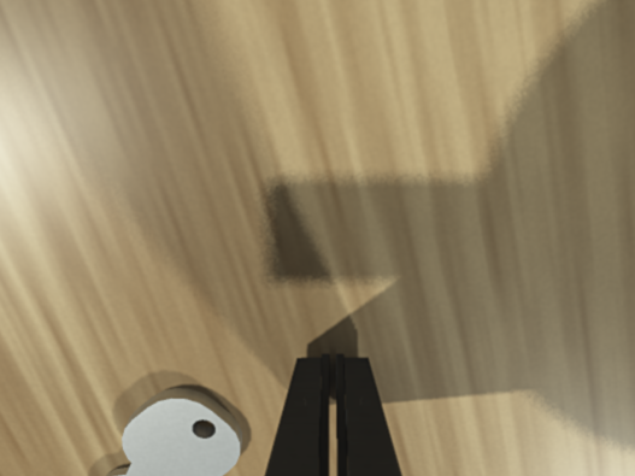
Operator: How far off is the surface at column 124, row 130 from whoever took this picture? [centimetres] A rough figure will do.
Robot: 10 centimeters
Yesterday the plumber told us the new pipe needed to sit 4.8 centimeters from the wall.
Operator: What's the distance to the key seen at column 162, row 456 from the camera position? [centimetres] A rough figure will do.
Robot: 12 centimeters
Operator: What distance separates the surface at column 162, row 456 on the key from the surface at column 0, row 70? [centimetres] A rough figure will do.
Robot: 7 centimeters
